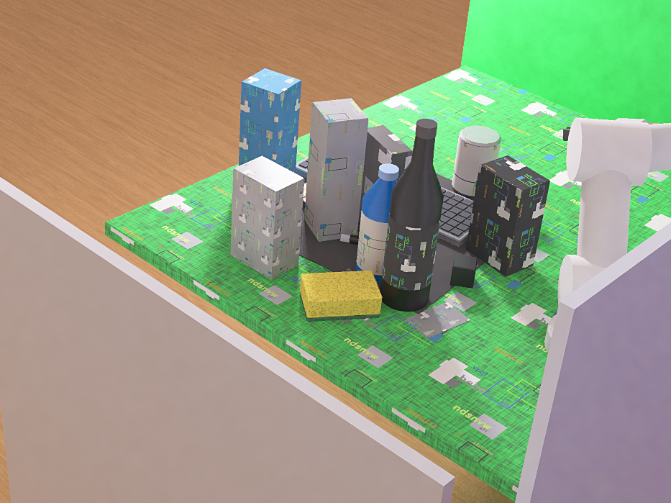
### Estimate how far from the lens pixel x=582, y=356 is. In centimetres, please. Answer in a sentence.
I'd say 139 centimeters.

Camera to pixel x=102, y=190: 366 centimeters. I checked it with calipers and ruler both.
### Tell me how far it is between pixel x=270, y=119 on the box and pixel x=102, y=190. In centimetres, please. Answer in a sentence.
I get 170 centimeters.

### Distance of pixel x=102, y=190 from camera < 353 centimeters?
No.

